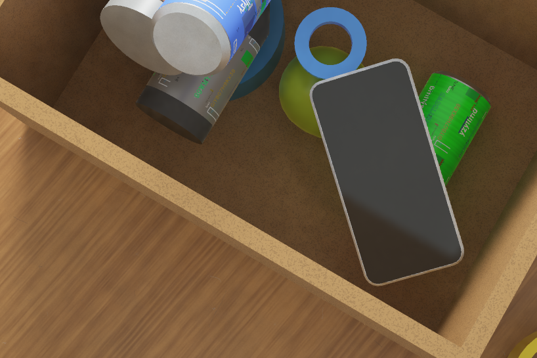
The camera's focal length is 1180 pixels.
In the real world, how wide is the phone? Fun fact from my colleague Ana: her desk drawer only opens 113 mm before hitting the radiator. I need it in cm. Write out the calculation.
Distance ≈ 86.1 cm
Endpoints: (337, 187), (436, 157)
Size in the image = √((436 − 337)² + (187 − 157)²) = 103 px
Physical size = distance × size in the image / focal length = 86.1 × 103 / 1180 = 7.5 cm
